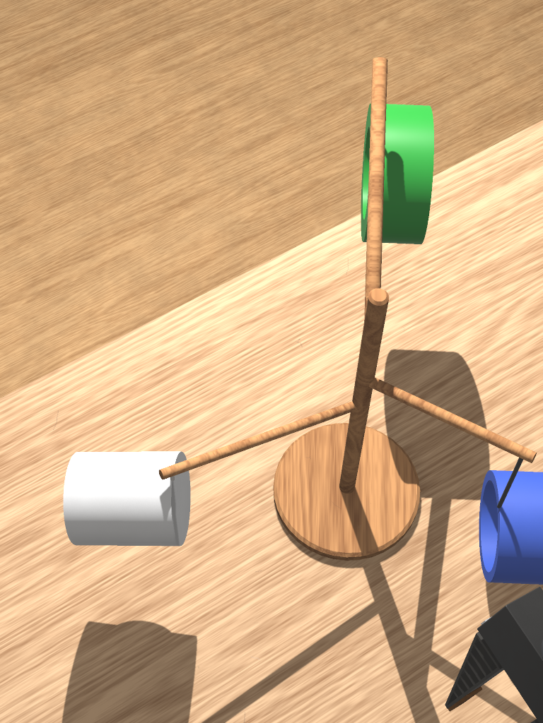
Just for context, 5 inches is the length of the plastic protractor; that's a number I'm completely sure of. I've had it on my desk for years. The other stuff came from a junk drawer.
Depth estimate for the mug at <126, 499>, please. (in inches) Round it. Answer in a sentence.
The scene depth at the mug at <126, 499> is 33 inches.

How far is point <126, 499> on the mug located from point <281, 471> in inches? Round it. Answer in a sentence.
Measured in 3D, the distance from point <126, 499> on the mug to point <281, 471> is 9 inches.

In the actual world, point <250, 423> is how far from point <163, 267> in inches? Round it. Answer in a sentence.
The 3D distance between point <250, 423> and point <163, 267> comes to 41 inches.

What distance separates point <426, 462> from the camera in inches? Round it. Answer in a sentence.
In camera coordinates, point <426, 462> has a depth of 42 inches.

